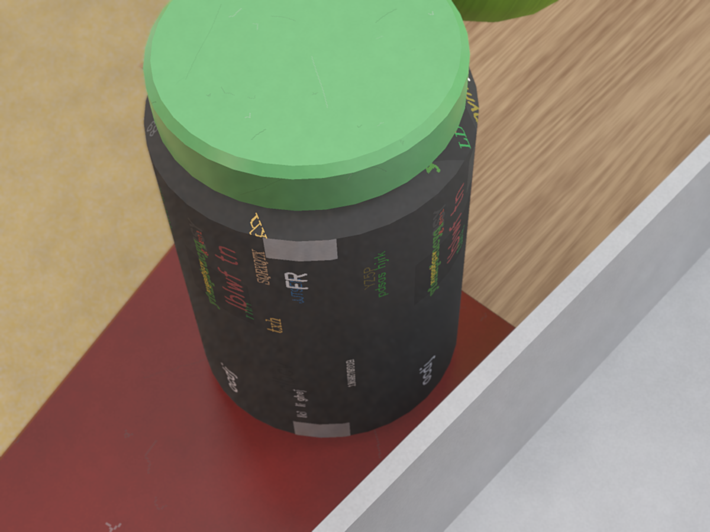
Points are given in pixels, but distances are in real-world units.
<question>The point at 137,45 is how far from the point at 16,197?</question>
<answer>The vector from the point at 16,197 to the point at 137,45 has a length of 25 centimeters.</answer>
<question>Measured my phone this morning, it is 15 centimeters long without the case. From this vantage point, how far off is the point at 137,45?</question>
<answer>The range from the camera to the point at 137,45 is 136 centimeters.</answer>
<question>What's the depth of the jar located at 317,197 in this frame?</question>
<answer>The depth of the jar located at 317,197 is 24 centimeters.</answer>
